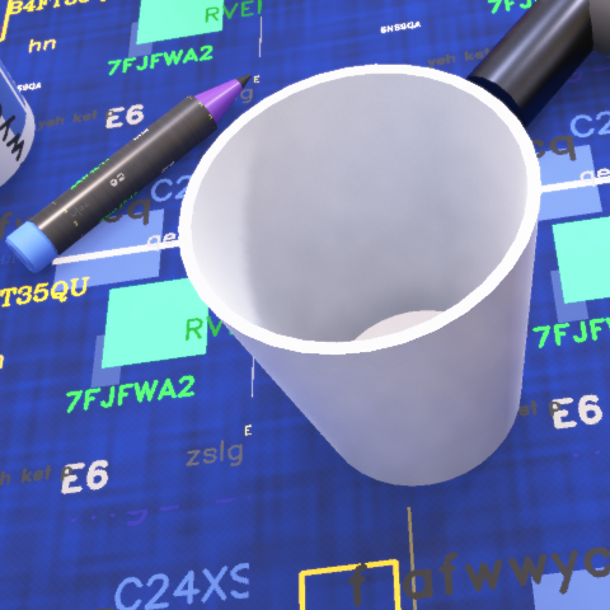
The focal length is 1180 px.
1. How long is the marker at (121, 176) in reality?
10.6cm.
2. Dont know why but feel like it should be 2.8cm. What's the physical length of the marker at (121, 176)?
10.6cm.
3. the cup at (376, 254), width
8.4cm.
